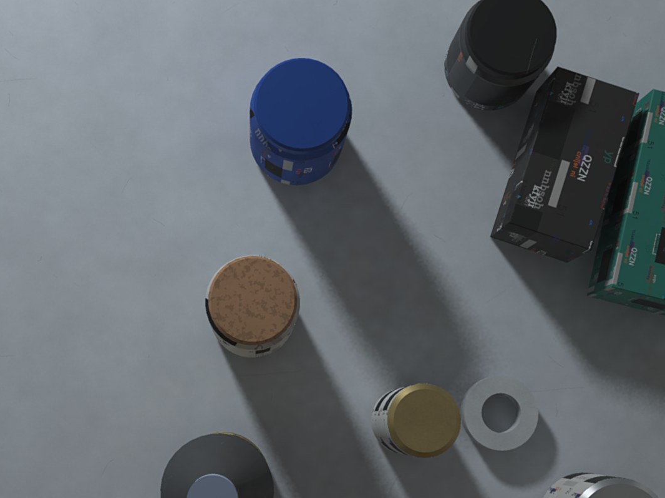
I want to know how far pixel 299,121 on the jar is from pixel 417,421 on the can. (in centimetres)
23.6 cm
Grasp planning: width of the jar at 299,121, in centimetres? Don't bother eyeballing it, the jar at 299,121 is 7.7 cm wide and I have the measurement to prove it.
7.7 cm
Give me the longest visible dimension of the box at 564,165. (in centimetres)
14.7 cm
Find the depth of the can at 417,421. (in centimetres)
92.9 cm
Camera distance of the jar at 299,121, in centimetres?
96.3 cm
